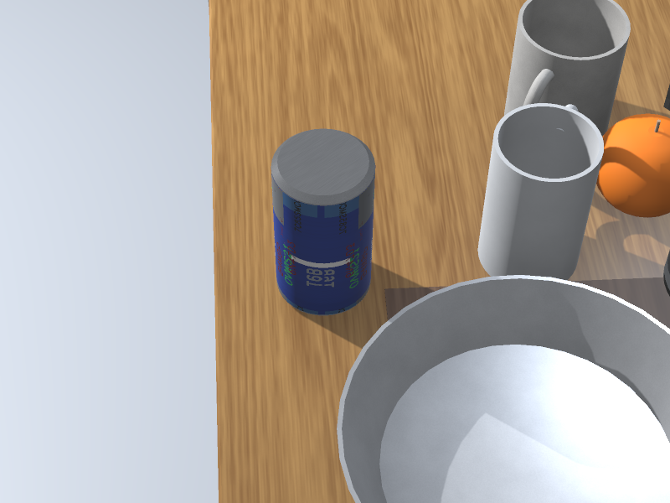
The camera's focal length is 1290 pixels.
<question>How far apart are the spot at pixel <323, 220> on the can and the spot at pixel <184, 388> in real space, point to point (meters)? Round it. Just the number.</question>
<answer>1.16</answer>
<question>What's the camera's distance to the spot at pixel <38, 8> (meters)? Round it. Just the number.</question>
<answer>2.48</answer>
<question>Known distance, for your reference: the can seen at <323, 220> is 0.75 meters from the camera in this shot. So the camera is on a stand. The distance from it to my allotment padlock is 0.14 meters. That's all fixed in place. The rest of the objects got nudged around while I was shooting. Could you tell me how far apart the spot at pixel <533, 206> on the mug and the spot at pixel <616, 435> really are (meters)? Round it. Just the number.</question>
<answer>0.14</answer>
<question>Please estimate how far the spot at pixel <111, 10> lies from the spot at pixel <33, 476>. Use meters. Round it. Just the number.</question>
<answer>0.94</answer>
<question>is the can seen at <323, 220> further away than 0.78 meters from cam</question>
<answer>No.</answer>
